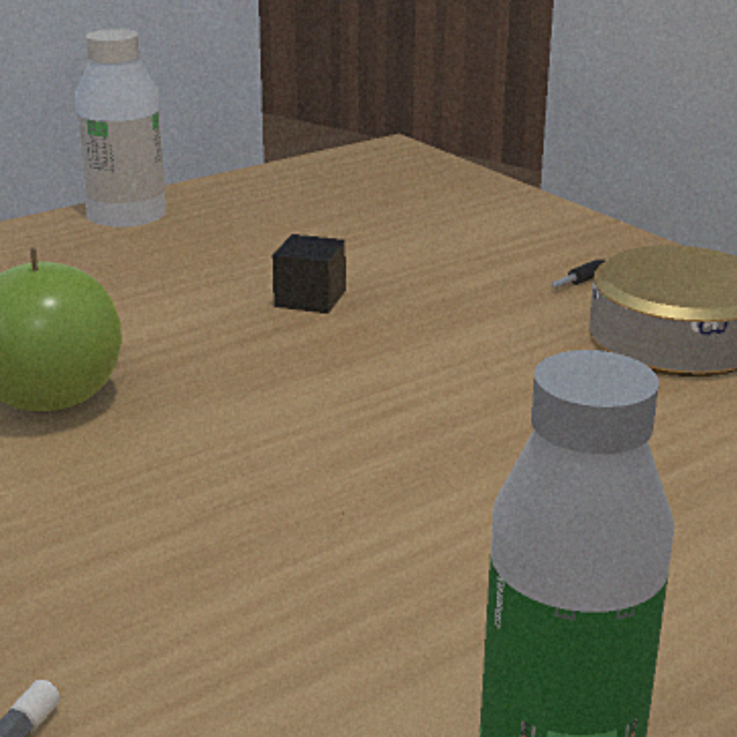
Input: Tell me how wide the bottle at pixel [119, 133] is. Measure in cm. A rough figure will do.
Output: 5 cm
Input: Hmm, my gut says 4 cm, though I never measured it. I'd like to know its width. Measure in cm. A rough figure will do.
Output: 5 cm
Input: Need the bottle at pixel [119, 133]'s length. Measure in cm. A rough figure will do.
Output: 11 cm
